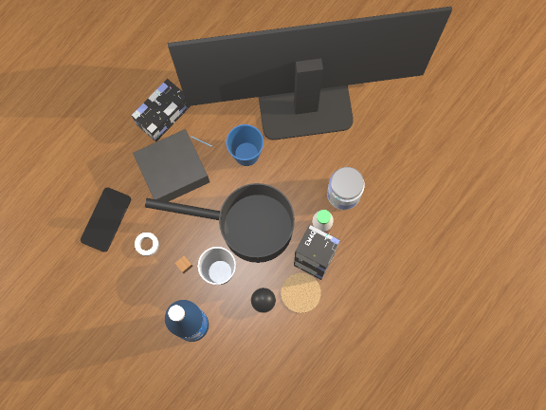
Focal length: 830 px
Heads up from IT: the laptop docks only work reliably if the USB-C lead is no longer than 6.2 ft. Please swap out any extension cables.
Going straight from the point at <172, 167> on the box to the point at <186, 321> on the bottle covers 1.3 ft.
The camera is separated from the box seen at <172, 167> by 6.3 ft.
